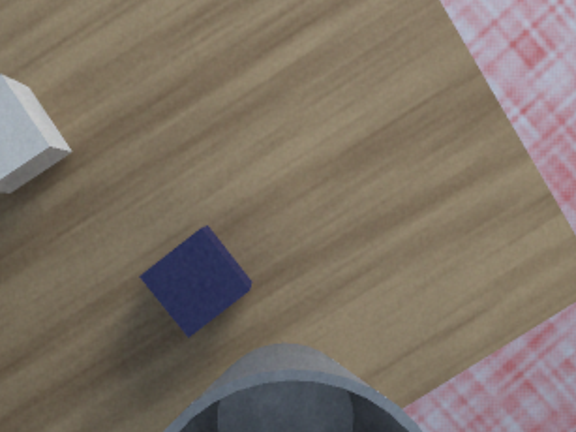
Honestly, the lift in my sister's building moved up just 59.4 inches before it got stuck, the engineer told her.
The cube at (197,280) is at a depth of 10.4 inches.
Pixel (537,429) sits 11.7 inches from the camera.
